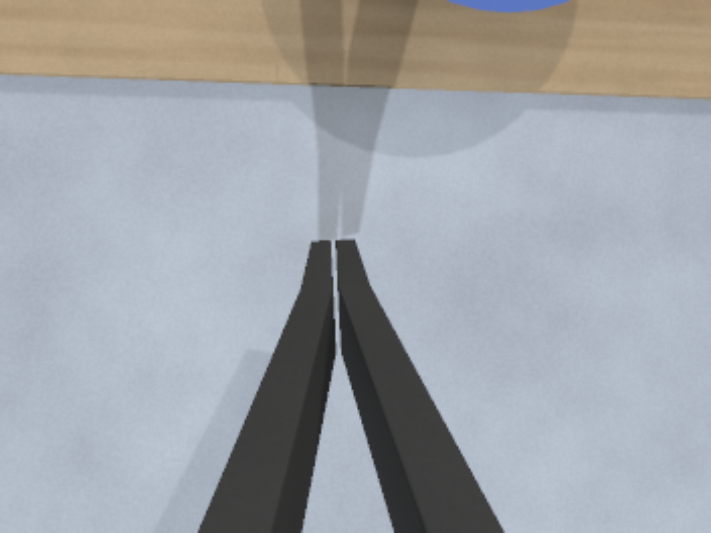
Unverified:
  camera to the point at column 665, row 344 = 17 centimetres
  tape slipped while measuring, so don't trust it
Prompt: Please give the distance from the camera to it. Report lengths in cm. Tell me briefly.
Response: That's 18.3 centimetres.

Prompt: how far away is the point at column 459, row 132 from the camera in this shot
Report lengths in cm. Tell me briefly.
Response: It's 17.2 centimetres away.

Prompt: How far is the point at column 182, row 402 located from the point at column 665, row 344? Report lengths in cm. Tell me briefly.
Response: I'd say 12.2 centimetres.

